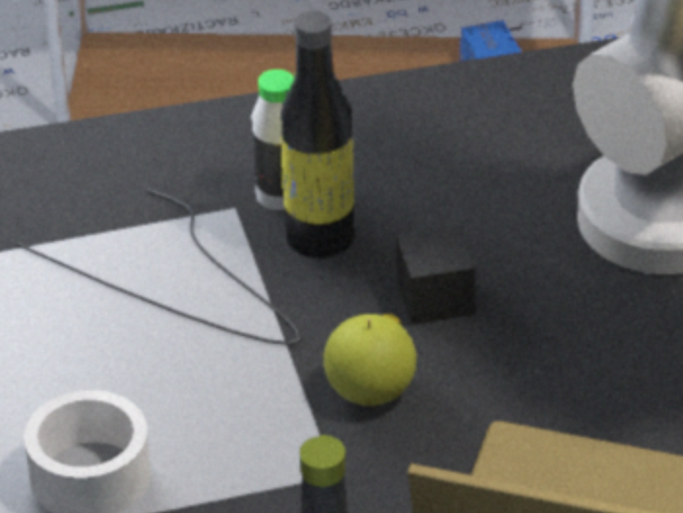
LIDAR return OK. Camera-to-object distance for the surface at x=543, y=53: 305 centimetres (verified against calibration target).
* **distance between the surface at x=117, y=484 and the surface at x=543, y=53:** 78 centimetres.
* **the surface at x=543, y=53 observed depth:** 305 centimetres.
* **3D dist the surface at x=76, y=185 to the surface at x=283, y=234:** 22 centimetres.
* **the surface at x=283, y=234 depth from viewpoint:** 284 centimetres.
